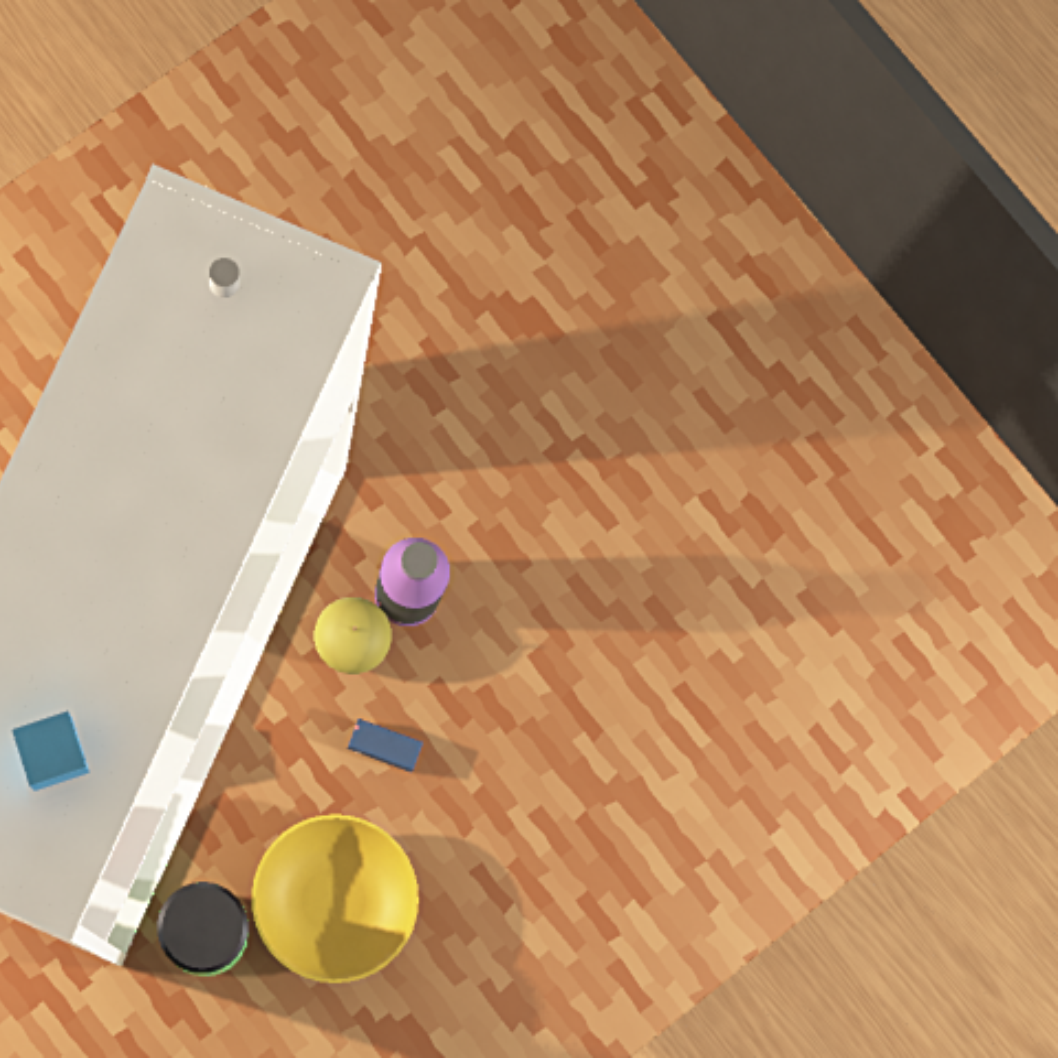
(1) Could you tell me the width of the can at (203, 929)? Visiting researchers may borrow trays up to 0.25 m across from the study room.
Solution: approx. 0.07 m
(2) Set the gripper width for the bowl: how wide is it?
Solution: approx. 0.14 m
